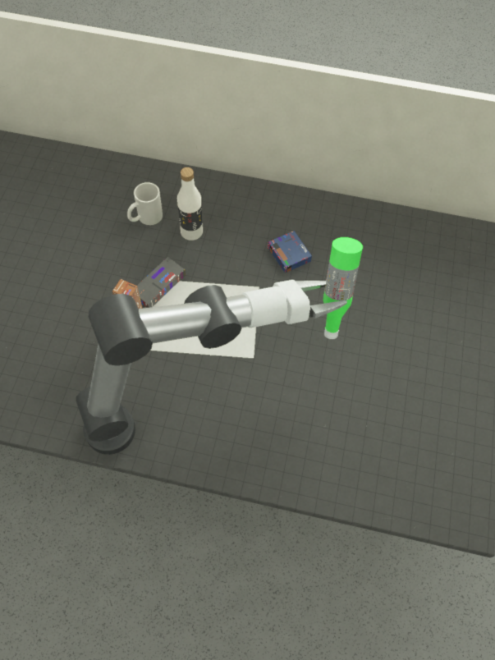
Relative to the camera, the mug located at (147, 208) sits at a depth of 67.3 inches.
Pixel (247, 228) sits 69.8 inches from the camera.
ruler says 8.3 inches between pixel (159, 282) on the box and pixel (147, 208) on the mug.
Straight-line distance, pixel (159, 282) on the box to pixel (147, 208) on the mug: 8.3 inches.
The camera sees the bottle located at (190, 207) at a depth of 63.8 inches.
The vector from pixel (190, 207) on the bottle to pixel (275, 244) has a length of 9.7 inches.
